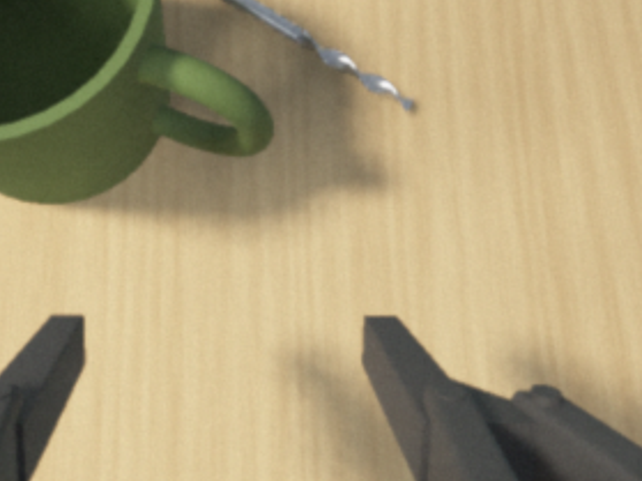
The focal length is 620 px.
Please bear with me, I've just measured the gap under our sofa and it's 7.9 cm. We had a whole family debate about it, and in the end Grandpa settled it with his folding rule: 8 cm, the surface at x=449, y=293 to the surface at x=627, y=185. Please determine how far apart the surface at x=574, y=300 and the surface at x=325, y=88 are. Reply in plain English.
The vector from the surface at x=574, y=300 to the surface at x=325, y=88 has a length of 11.5 cm.
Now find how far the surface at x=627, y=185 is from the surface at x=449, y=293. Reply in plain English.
The 3D distance between the surface at x=449, y=293 and the surface at x=627, y=185 comes to 8 cm.
